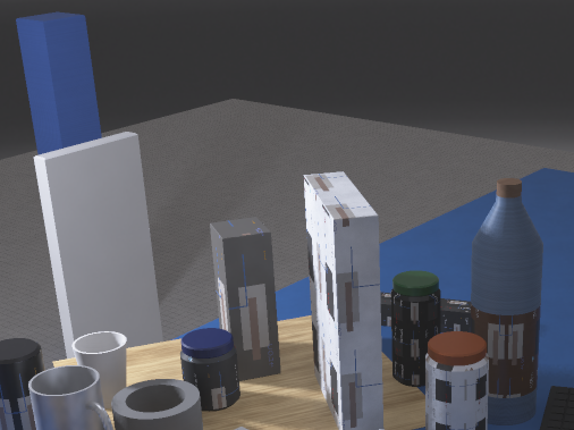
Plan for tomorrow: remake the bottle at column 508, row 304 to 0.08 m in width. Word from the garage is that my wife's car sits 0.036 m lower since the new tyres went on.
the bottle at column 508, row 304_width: 0.09 m
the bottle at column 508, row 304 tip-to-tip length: 0.32 m
